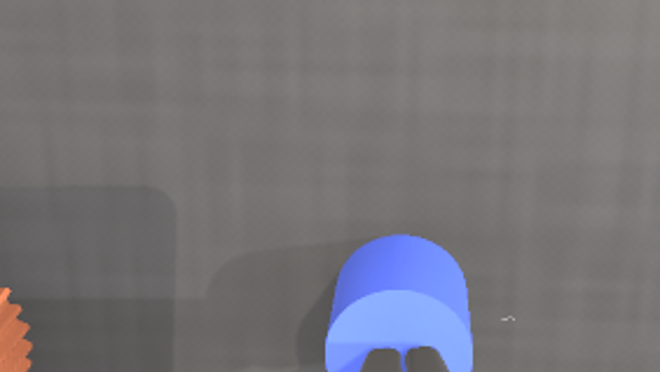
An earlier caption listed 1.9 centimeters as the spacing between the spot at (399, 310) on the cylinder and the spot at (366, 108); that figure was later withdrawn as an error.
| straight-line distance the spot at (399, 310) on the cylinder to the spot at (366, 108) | 4 centimeters |
